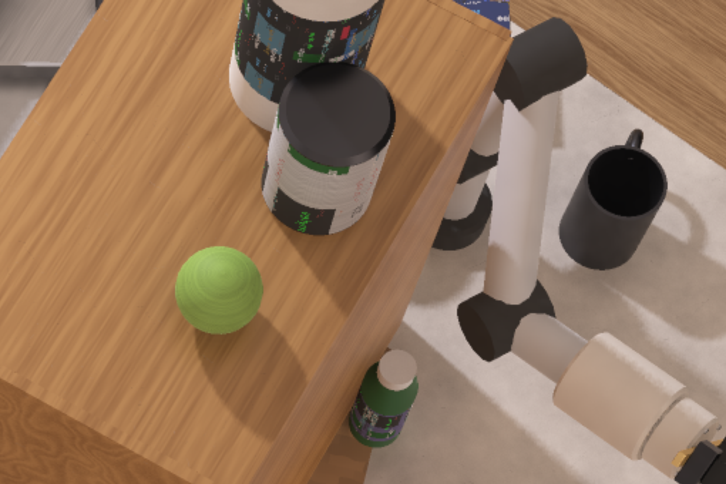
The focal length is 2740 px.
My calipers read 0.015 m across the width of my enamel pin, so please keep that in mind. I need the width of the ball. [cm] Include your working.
Distance ≈ 175.2 cm
Edge pixels: (175, 290), (262, 290)
Apparent size = 262 - 175 = 87 px
True size = distance × apparent size / focal length = 175.2 × 87 / 2740 = 5.6 cm
